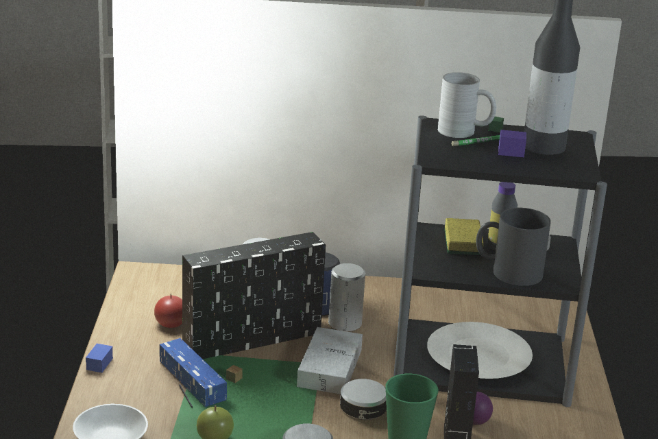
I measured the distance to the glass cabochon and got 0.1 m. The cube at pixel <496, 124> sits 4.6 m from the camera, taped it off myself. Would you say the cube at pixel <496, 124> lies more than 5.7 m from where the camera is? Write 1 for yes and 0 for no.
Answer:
0
